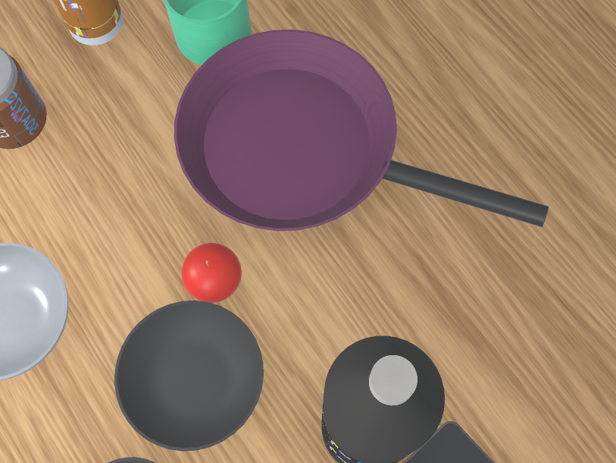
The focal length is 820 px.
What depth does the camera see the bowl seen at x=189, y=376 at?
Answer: around 32.8 inches
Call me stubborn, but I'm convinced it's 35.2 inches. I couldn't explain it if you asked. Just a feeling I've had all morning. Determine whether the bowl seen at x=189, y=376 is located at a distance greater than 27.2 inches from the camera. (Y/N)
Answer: Y
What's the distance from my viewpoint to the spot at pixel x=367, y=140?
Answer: around 36.1 inches
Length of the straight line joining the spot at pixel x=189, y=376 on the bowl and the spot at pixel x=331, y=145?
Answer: around 11.7 inches
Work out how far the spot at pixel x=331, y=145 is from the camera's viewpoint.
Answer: around 36 inches
